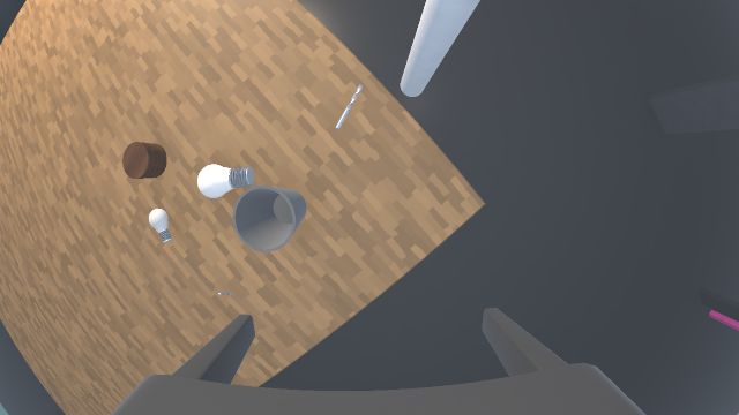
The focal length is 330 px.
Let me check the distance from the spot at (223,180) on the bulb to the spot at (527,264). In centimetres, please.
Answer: 123.1cm.
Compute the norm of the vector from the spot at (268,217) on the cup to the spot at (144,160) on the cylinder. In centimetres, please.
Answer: 19.6cm.
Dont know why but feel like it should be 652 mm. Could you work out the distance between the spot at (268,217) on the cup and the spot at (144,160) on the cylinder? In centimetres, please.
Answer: 19.6cm.
